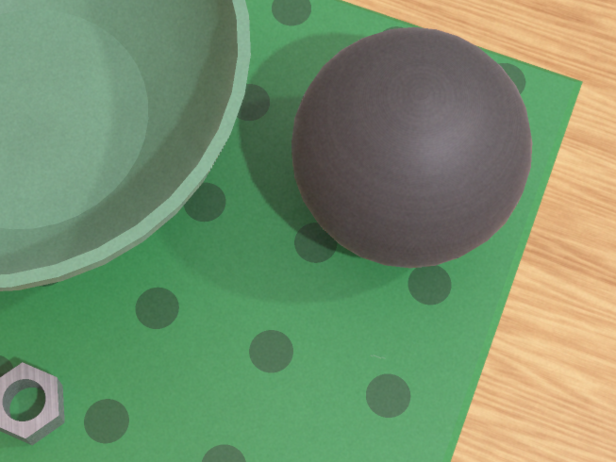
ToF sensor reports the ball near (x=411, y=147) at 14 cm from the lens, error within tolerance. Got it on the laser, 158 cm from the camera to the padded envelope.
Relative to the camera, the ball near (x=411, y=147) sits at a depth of 14 cm.
